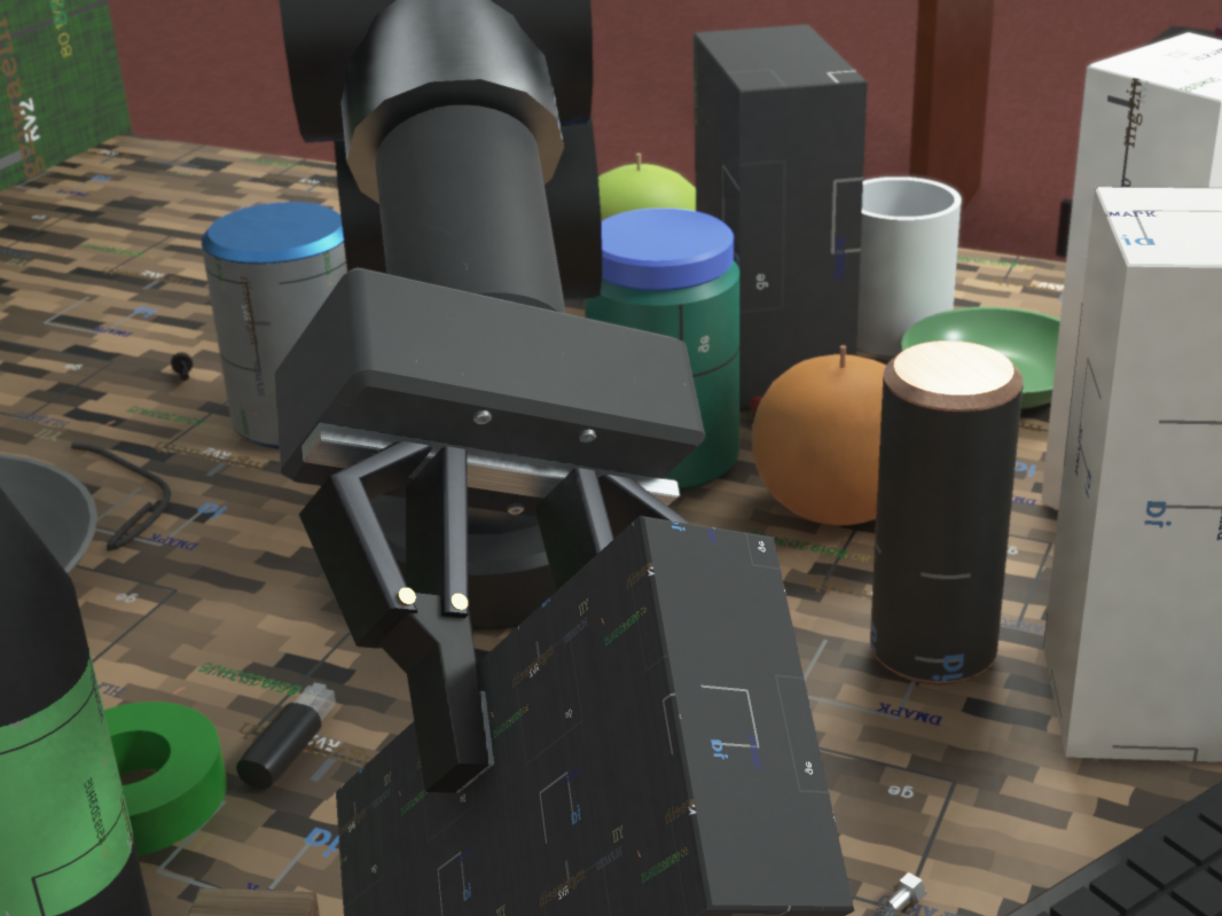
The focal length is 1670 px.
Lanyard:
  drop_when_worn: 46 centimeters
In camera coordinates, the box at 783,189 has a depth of 84 centimeters.
